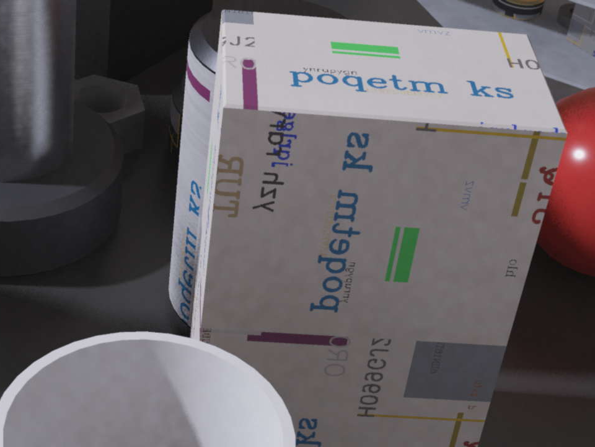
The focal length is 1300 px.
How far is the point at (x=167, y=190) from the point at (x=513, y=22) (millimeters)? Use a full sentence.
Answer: The 3D distance between the point at (x=167, y=190) and the point at (x=513, y=22) comes to 1640 millimeters.
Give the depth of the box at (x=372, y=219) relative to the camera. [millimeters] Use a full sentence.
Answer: The camera sees the box at (x=372, y=219) at a depth of 380 millimeters.
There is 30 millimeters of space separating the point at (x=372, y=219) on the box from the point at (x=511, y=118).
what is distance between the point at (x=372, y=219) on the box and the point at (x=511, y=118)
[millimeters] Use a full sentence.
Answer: Between the point at (x=372, y=219) on the box and the point at (x=511, y=118), the distance is 30 millimeters.
